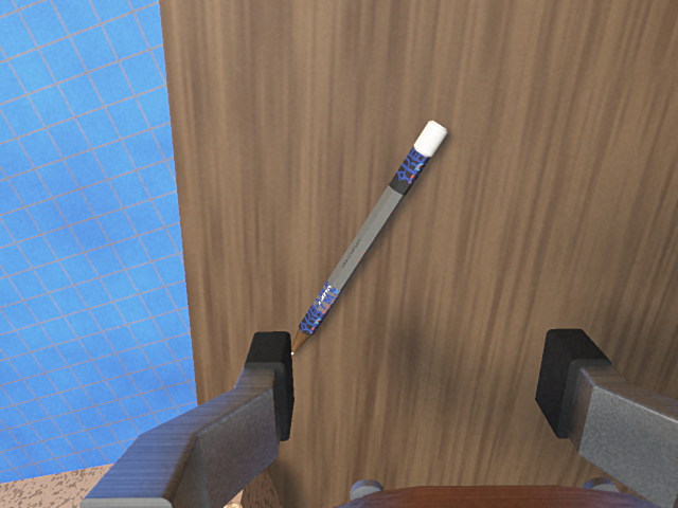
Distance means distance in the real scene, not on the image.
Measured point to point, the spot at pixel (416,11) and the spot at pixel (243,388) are 5.3 in apart.
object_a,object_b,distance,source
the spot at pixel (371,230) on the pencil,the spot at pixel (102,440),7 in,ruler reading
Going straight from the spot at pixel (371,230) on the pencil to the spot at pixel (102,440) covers 7 in.
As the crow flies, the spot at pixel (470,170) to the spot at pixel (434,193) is 0.6 in.
